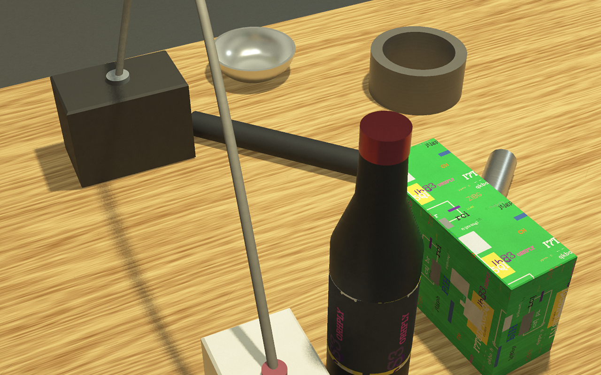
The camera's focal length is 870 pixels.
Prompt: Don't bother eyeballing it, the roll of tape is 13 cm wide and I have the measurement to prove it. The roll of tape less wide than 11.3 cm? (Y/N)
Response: N

